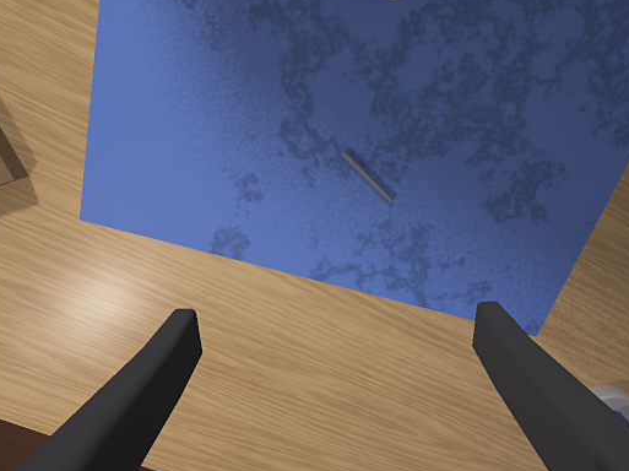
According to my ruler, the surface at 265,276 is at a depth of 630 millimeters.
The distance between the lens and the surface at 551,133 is 546 millimeters.
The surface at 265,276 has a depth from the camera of 630 millimeters.
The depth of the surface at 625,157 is 553 millimeters.
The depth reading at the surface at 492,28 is 507 millimeters.
